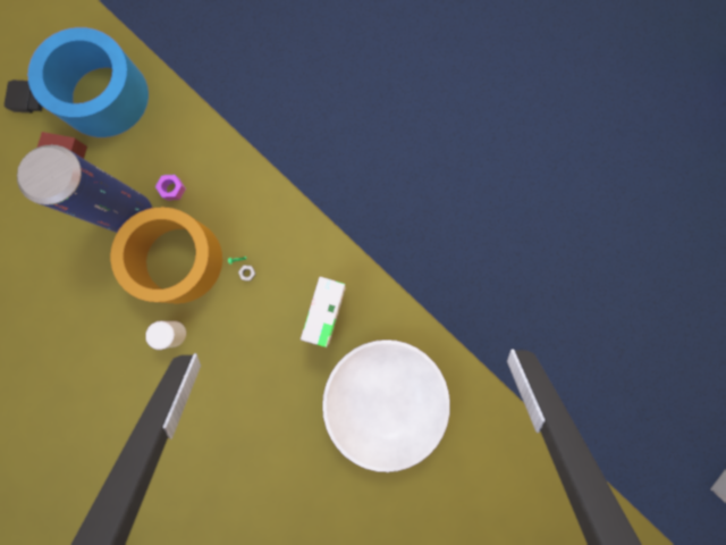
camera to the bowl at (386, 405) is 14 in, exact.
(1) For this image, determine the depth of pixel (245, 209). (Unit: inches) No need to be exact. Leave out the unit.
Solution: 15
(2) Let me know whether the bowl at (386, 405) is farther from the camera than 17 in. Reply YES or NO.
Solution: NO
